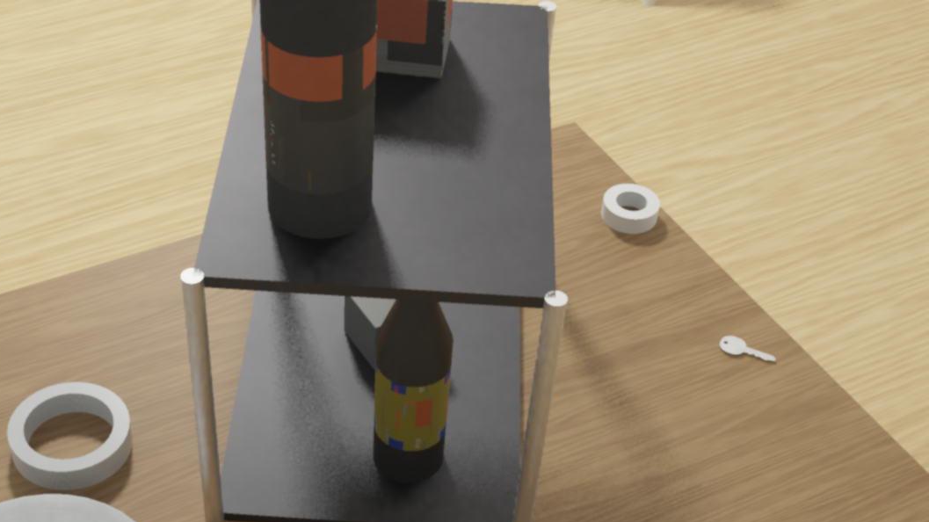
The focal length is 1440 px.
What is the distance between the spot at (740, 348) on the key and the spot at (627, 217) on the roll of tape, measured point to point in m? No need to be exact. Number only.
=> 0.19
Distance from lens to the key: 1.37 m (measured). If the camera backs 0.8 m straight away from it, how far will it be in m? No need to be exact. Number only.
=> 2.17
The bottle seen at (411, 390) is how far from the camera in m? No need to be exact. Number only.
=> 1.15
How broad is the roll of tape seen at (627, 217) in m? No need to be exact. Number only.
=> 0.06
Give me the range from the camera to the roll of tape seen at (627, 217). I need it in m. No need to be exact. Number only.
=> 1.48
